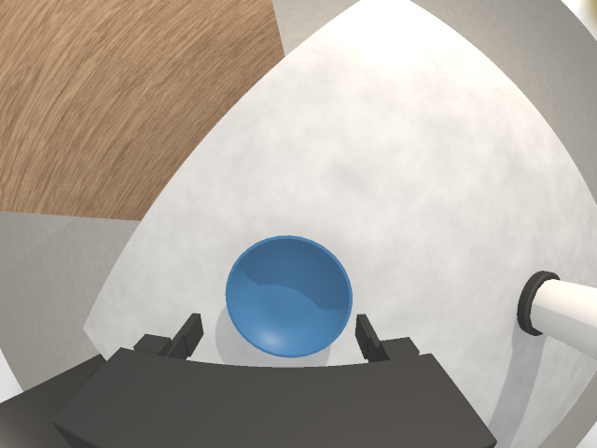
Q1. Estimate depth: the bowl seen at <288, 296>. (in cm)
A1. 26 centimeters

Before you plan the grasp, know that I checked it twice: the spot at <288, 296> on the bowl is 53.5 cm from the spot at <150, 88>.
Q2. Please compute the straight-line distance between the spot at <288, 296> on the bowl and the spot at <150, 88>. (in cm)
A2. 53.5 centimeters

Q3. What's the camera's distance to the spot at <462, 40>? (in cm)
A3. 25.2 centimeters

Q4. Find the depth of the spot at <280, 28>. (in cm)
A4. 125.9 centimeters

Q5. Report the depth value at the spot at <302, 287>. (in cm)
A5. 25.9 centimeters

